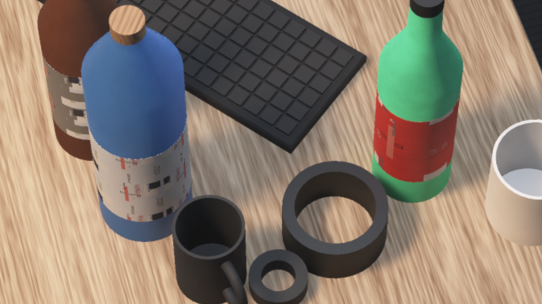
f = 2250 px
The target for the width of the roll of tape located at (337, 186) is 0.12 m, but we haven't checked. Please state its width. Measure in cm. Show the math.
Distance from the camera ≈ 207.6 cm
Endpoints: (282, 219), (387, 219)
Size in the image = 387 - 282 = 105 px
True size = distance from the camera * size in the image / focal length = 207.6 * 105 / 2250 = 9.7 cm
